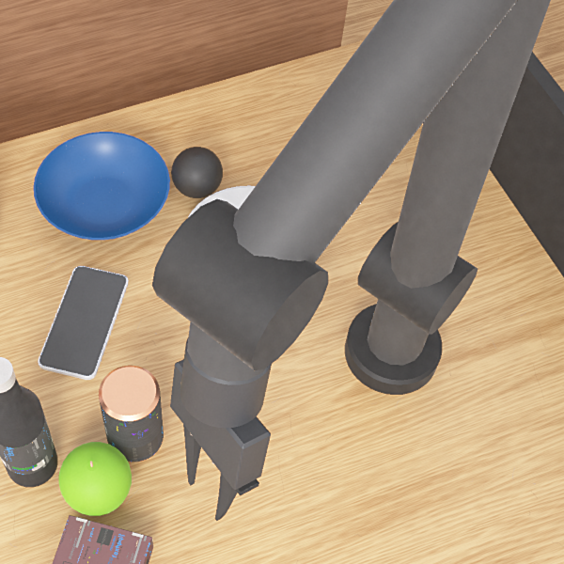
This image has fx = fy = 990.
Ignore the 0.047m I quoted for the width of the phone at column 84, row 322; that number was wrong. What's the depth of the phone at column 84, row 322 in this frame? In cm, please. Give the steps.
Physical size ≈ 7.4 cm
Opposite edges: (56, 312), (110, 332)
Size in pixels = sqrt((110 - 56)^2 + (332 - 312)^2) = 58 px
Depth = focal length * physical size / size in pixels = 990 * 7.4 / 58 = 126.3 cm
